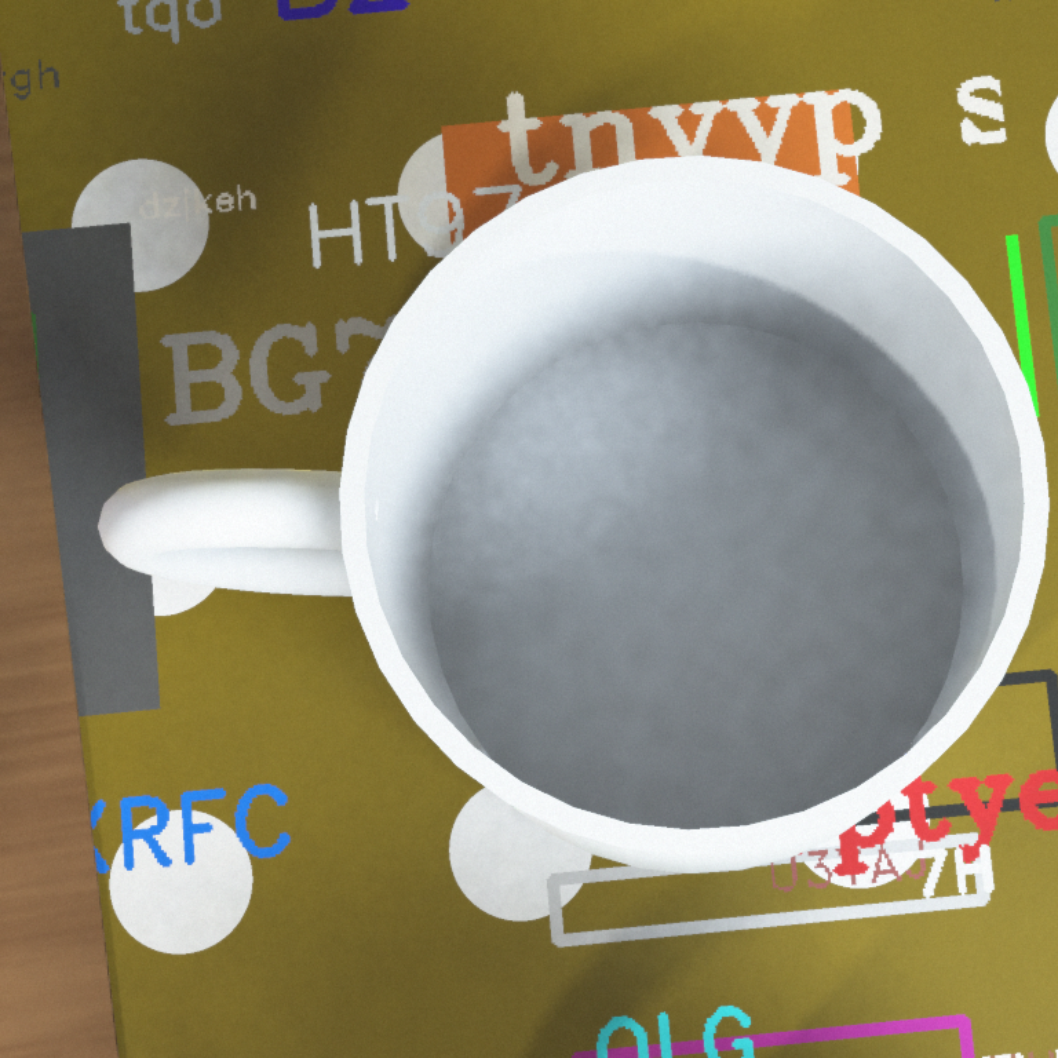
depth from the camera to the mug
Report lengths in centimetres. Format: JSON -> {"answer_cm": 38.5}
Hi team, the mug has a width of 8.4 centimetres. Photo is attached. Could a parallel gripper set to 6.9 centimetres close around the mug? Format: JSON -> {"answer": false}
